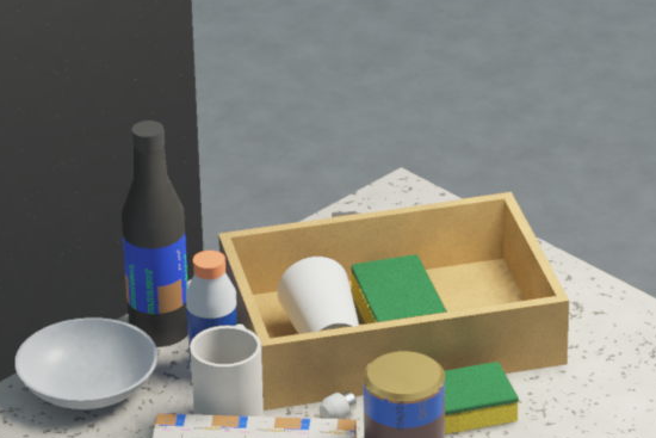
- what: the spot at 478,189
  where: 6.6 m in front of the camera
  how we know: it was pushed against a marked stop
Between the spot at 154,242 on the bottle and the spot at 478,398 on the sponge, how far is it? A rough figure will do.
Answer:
Straight line: 0.5 m.
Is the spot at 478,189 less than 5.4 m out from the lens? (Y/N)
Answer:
N.
